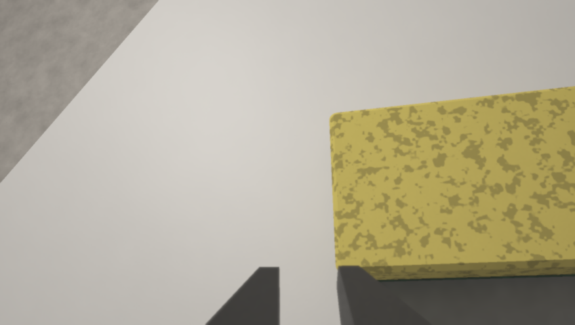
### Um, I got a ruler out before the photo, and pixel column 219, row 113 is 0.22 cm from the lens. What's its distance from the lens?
I think there's been a mix-up: it looks like 0.218 meters, not 0.22 cm.

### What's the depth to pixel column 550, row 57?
Roughly 0.189 meters from the viewpoint.

